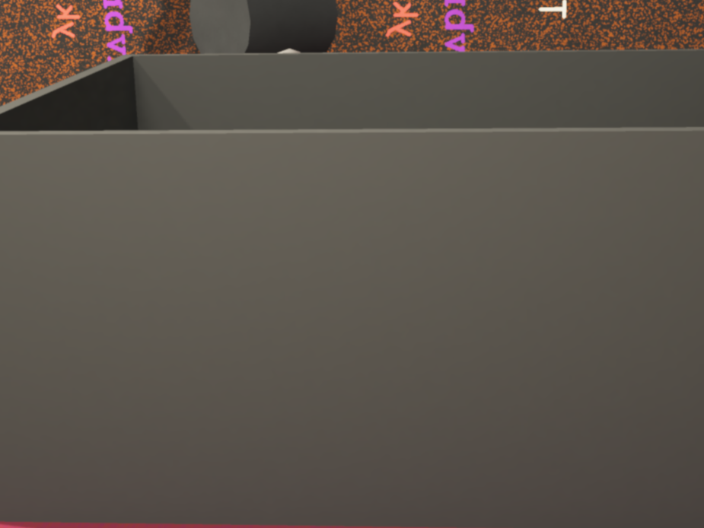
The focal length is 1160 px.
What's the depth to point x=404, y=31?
approximately 115 centimeters
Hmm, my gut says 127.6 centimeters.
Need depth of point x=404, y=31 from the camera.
approximately 115 centimeters
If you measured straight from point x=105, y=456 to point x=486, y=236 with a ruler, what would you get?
approximately 18.7 centimeters
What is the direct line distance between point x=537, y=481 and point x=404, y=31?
approximately 74.1 centimeters
